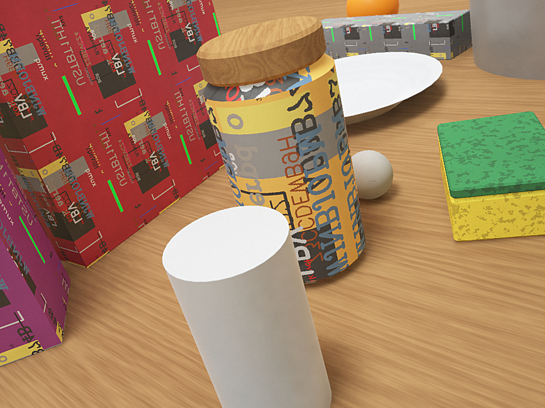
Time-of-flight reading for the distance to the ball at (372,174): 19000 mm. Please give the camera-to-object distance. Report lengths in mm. About 310 mm, going by the photo. Is 19000 mm a typo?
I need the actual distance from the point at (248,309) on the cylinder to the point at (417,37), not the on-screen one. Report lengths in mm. Approx. 476 mm
